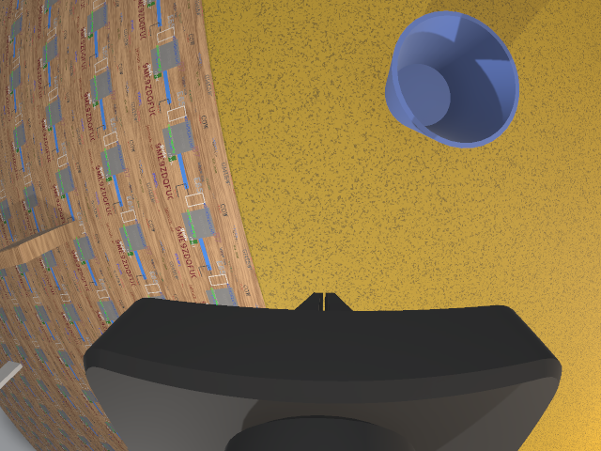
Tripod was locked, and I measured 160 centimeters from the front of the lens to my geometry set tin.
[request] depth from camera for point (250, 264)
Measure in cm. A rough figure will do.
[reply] Roughly 114 centimeters
